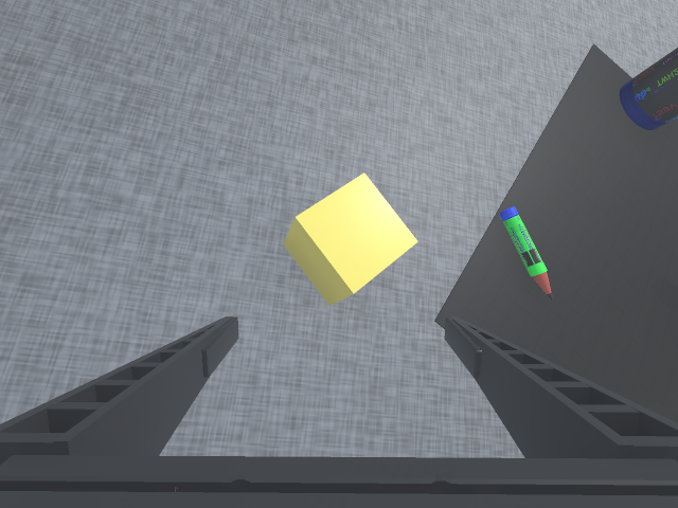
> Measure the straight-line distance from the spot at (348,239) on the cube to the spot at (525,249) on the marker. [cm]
18.4 cm
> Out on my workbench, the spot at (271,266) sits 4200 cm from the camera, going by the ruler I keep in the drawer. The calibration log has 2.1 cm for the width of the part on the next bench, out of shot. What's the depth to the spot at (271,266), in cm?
Roughly 25.2 cm. The 4200 cm figure must have the wrong number or unit.
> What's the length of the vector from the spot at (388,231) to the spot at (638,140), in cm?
39.3 cm
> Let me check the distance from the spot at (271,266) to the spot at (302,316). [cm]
4.3 cm
